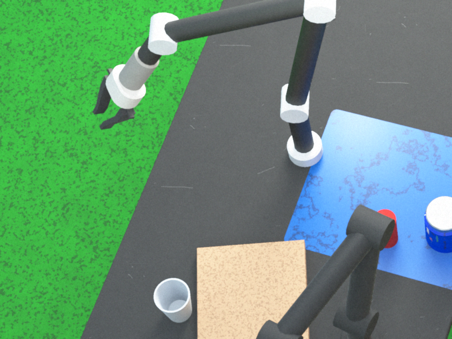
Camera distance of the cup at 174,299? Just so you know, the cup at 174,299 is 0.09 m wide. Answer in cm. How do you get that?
Real size ≈ 9.0 cm (given)
Edges: (160, 283), (190, 314)
Size in the image = √((190 - 160)² + (314 - 283)²) = 43 px
Focal length ≈ 1420 px
Distance from the camera = focal length × real size / size in the image = 1420 × 9.0 / 43 = 297.2 cm
